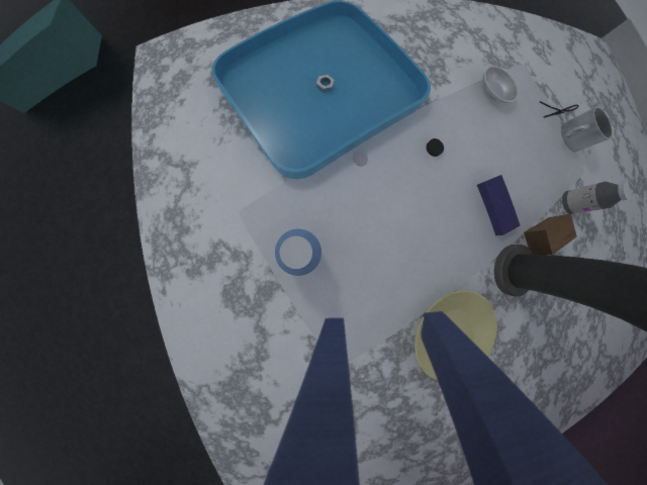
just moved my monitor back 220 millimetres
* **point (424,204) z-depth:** 430 millimetres
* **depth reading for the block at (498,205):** 413 millimetres
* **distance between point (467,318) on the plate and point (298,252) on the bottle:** 324 millimetres
